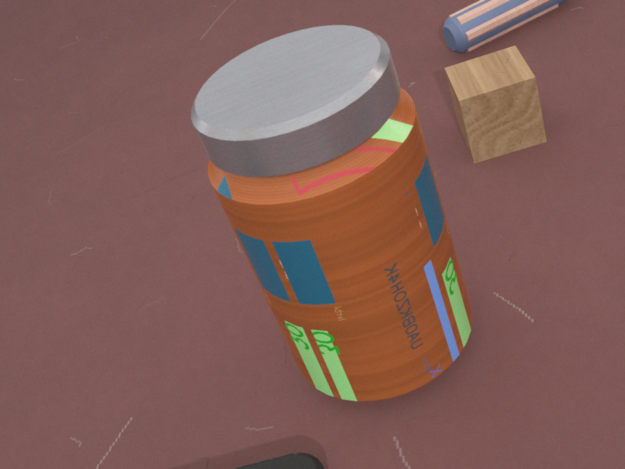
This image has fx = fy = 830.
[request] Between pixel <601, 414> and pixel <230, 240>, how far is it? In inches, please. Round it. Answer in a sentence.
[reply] Pixel <230, 240> and pixel <601, 414> are 7 in apart.
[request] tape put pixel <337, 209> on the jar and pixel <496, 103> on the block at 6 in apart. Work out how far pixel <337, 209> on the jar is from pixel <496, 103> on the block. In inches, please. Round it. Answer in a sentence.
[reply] Between pixel <337, 209> on the jar and pixel <496, 103> on the block, the distance is 6 in.
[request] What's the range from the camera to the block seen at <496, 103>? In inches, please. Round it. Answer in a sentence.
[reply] Relative to the camera, the block seen at <496, 103> sits at a depth of 14 in.
